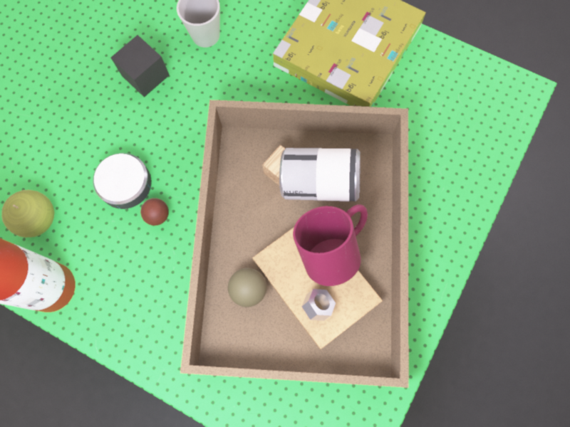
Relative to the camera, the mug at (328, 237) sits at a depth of 79.1 cm.
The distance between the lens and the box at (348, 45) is 87.8 cm.
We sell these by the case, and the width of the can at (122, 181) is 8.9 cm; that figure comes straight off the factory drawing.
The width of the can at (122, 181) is 8.9 cm.
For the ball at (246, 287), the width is 5.4 cm.
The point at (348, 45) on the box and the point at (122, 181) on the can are 42.2 cm apart.
